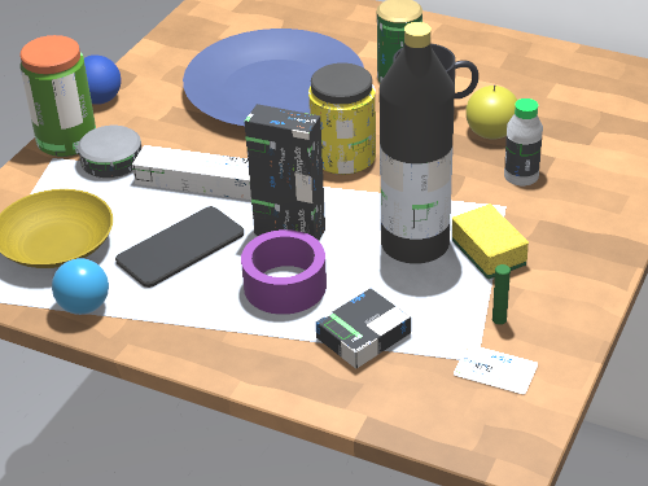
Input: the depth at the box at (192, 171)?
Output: About 1.77 meters.
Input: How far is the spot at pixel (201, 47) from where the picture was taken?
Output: About 2.08 meters.
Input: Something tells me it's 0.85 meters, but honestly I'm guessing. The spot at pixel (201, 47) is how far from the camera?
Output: About 2.08 meters.
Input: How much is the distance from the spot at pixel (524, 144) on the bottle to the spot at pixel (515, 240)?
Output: About 0.17 meters.
